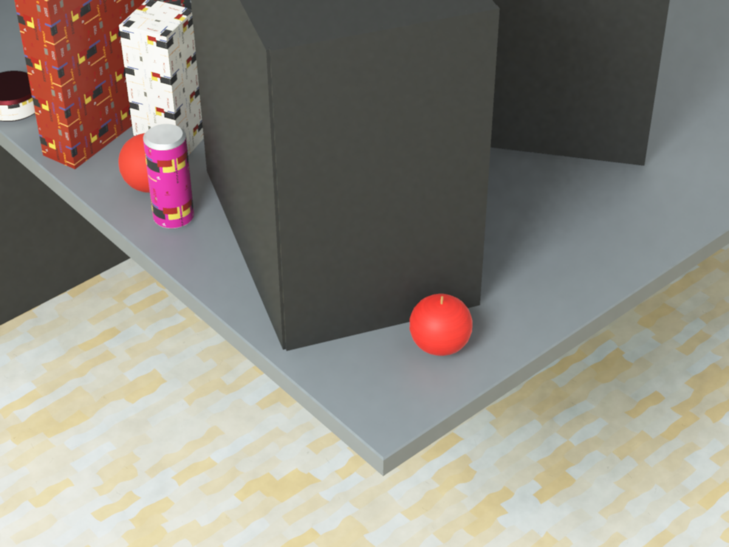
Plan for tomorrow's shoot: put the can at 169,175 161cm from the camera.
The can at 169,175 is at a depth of 183cm.
